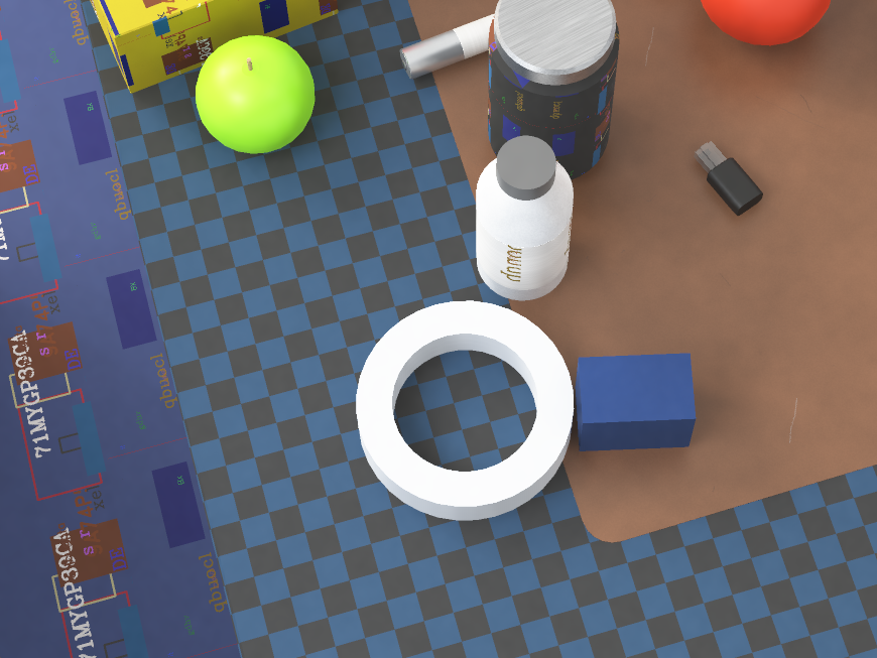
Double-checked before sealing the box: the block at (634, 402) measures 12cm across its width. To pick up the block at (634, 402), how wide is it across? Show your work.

Physical size = 12.0 cm (as stated)
Answer: 12.0 cm
